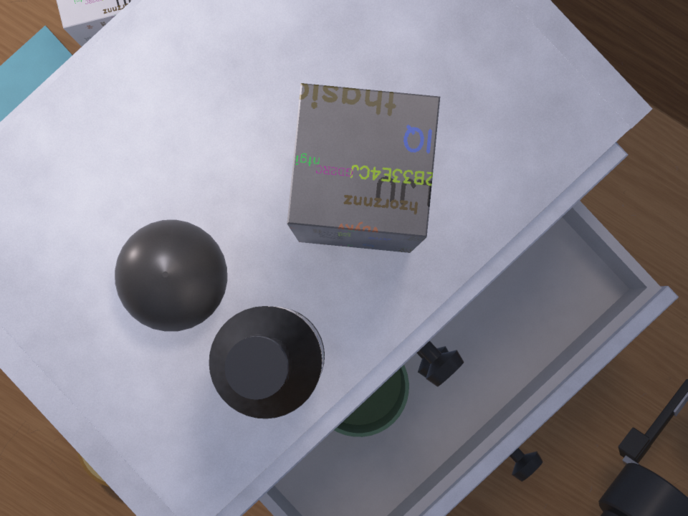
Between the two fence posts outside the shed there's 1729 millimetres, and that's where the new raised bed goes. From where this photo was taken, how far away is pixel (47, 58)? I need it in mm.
1700 millimetres.

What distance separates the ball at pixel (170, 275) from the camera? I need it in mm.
976 millimetres.

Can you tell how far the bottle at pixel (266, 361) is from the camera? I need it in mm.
810 millimetres.

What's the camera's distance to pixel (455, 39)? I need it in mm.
1047 millimetres.

